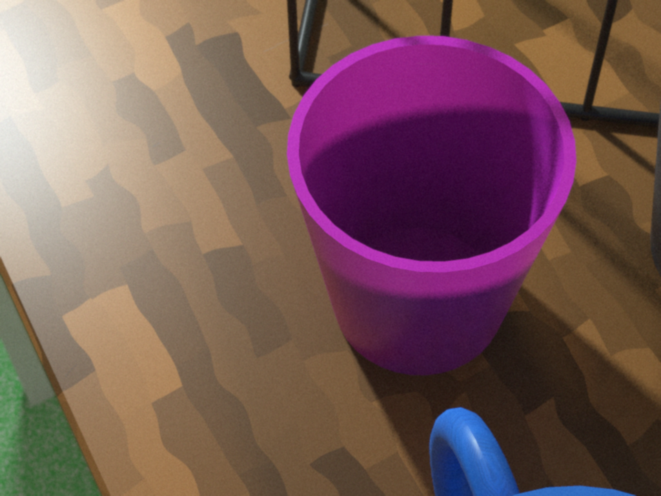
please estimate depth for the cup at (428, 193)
423 mm.

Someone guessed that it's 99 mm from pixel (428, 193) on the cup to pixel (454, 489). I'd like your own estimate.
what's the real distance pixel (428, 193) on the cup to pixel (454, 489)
102 mm.

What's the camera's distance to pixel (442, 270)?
342 mm.

